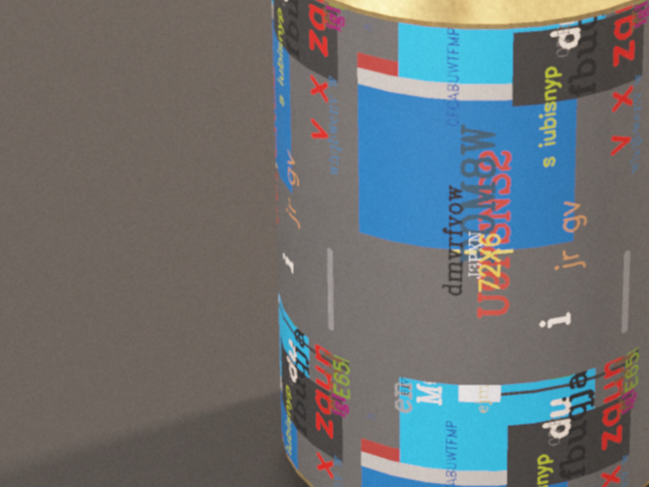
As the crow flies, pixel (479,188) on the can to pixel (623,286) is 3.7 centimeters.
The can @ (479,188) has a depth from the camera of 56.3 centimeters.
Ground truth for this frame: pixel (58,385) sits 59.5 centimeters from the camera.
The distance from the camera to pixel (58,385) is 59.5 centimeters.
